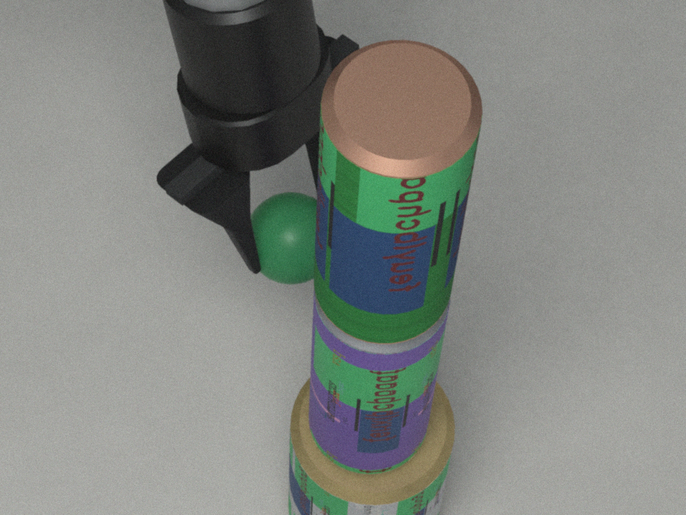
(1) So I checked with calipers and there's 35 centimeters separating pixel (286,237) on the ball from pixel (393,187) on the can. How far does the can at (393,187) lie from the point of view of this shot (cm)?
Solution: approx. 88 centimeters
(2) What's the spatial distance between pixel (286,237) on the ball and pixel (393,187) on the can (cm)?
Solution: 35 centimeters
